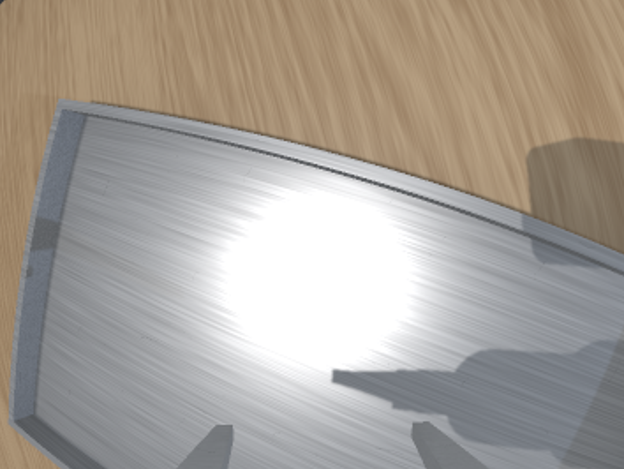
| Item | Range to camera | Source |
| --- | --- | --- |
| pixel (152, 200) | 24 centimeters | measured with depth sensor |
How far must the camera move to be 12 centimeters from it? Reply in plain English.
That would be 12 centimeters.
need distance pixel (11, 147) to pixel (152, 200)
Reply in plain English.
It comes to 16 centimeters.
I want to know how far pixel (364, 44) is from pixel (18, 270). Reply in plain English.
28 centimeters
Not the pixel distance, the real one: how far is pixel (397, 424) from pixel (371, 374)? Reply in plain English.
It comes to 2.7 centimeters.
